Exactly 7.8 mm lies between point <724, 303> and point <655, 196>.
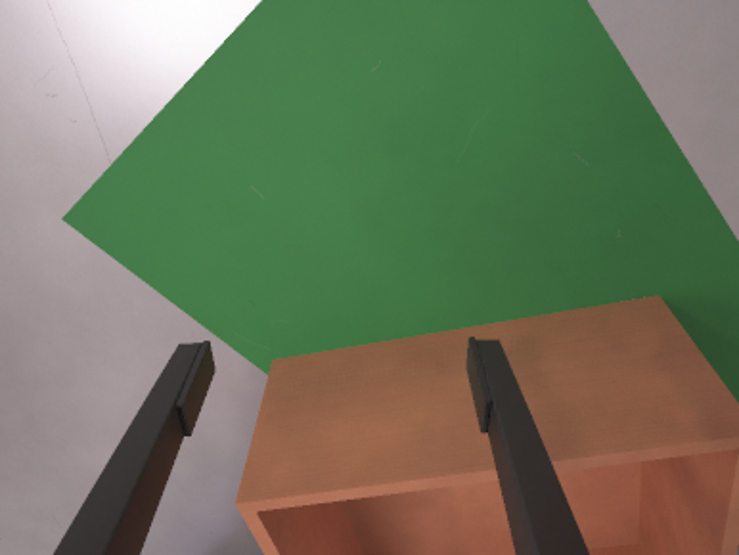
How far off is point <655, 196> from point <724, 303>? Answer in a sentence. 7.8 mm can't be right. It looks like about 7.8 cm.
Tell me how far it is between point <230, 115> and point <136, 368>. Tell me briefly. Straight line: 16.1 cm.
